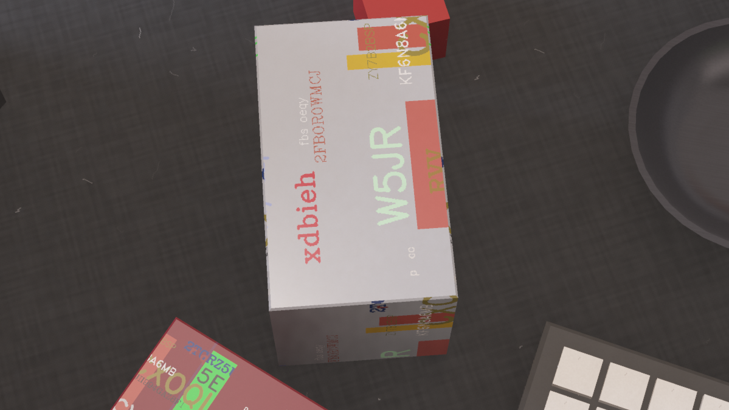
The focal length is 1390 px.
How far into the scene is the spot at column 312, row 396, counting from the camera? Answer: 56 cm
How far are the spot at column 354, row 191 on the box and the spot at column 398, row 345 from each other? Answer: 7 cm
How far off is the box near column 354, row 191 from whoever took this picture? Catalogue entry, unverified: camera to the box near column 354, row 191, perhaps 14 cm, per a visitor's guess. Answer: 51 cm
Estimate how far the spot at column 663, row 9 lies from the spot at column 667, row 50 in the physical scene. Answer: 5 cm
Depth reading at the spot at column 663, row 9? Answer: 63 cm
